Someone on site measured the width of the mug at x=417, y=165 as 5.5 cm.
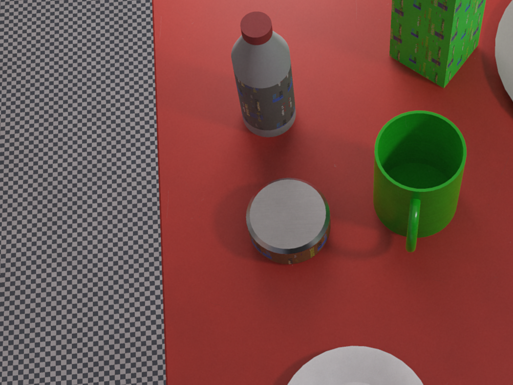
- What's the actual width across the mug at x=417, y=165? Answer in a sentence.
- The true width of the mug at x=417, y=165 is 5.5 cm.
